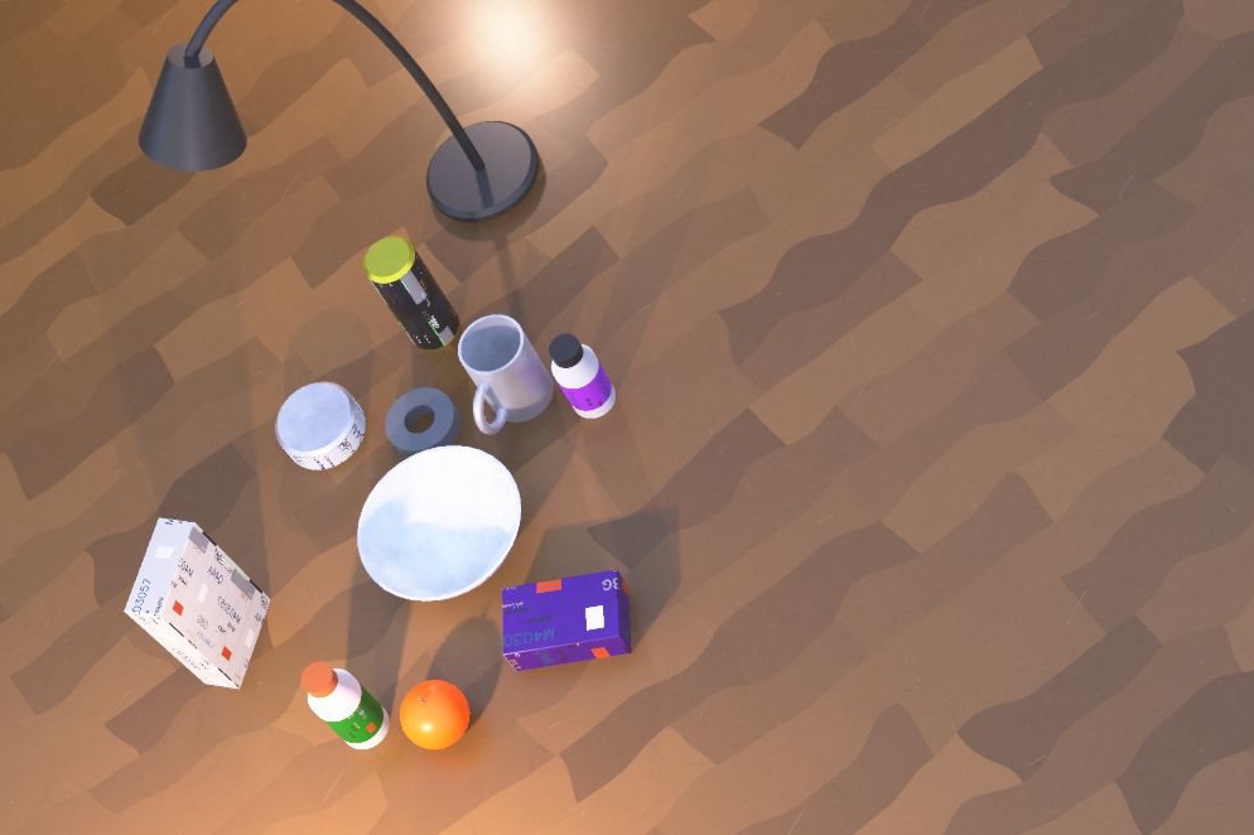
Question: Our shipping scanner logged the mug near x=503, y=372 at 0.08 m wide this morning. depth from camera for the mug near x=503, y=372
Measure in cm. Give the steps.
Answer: Real span ≈ 8.0 cm (from the question)
Edge pixels: (474, 381), (537, 356)
Apparent span = √((537 - 474)² + (381 - 356)²) = 68 px
Focal length ≈ 2360 px
Depth = focal length × real span / apparent span = 2360 × 8.0 / 68 = 277.6 cm
